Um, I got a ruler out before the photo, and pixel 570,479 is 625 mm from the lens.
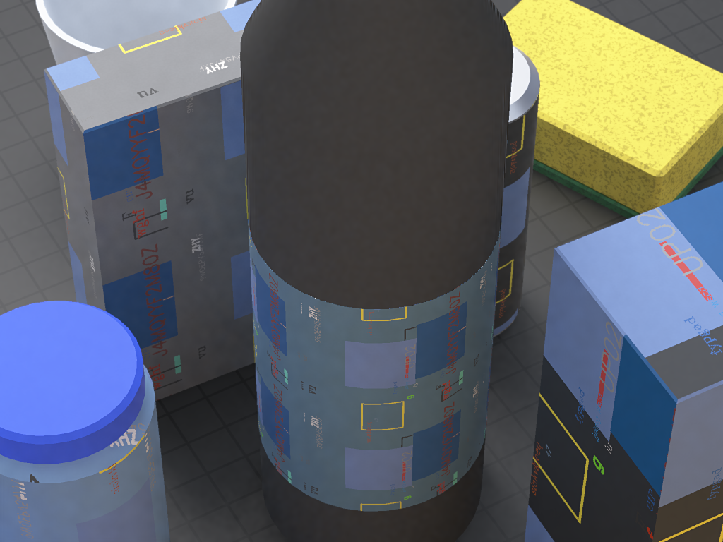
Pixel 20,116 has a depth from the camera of 825 mm.
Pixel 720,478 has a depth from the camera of 581 mm.
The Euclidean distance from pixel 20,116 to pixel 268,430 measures 215 mm.
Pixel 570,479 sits 625 mm from the camera.
